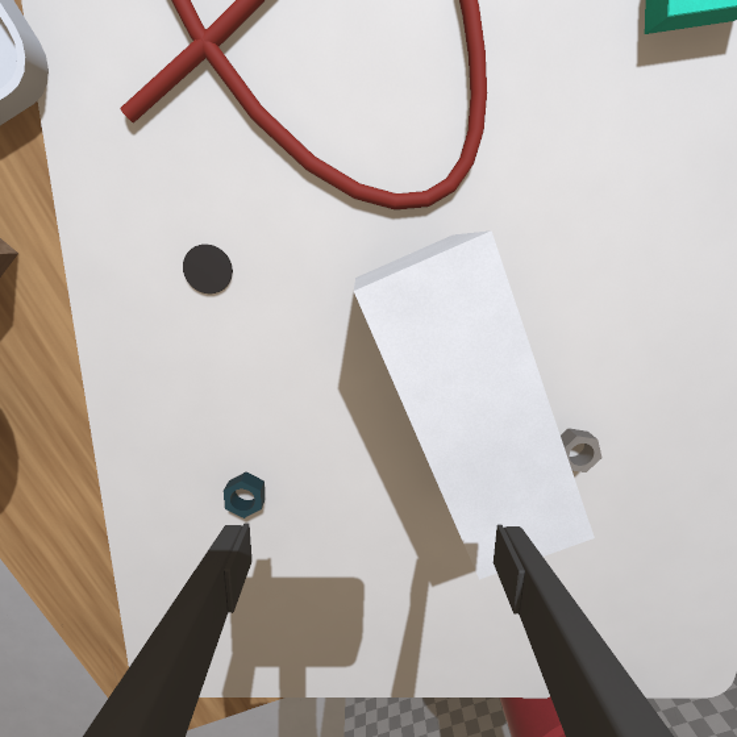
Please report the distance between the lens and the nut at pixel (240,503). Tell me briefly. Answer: Somewhere near 23.5 centimeters.
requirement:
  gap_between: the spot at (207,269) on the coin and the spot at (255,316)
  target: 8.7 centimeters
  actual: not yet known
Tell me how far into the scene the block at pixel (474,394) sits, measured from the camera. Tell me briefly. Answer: Roughly 15.9 centimeters.
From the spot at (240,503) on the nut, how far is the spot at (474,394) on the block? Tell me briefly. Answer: Around 14.6 centimeters, point to point.
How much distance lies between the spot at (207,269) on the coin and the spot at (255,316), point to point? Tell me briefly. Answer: 3.1 centimeters
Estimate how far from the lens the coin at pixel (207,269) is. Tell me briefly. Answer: The depth is 20.4 centimeters.
